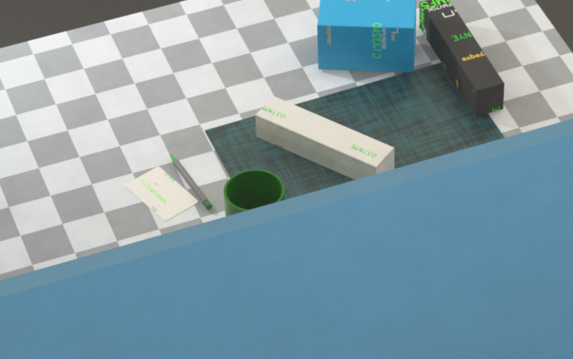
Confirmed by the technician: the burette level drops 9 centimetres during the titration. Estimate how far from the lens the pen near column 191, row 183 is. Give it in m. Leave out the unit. 2.89
